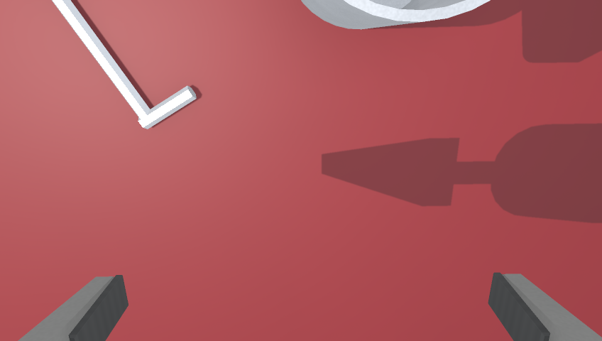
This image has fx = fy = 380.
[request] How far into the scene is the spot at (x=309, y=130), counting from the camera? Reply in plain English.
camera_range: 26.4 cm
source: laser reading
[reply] The depth is 26.4 cm.
